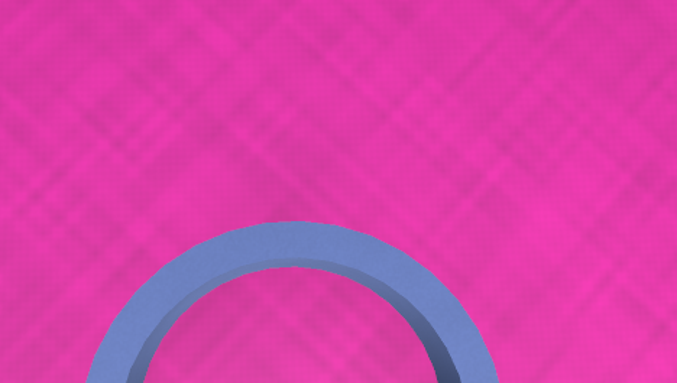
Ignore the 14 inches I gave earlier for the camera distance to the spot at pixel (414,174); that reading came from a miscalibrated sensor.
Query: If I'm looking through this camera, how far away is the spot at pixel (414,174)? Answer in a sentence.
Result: The distance from the camera to the spot at pixel (414,174) is 7.3 inches.
